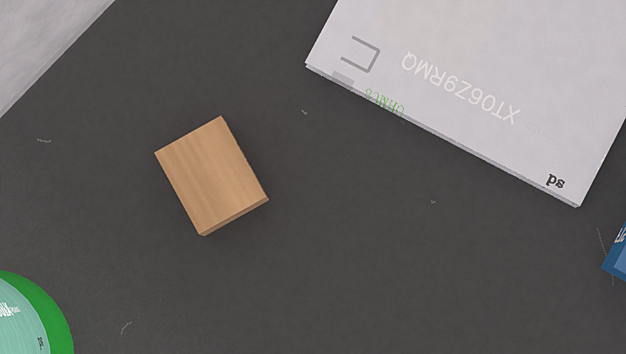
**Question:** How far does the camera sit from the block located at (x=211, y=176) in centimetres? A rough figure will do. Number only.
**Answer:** 49

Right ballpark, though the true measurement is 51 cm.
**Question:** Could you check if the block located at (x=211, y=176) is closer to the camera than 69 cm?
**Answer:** yes

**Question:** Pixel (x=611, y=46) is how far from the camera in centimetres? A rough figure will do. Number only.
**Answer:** 52

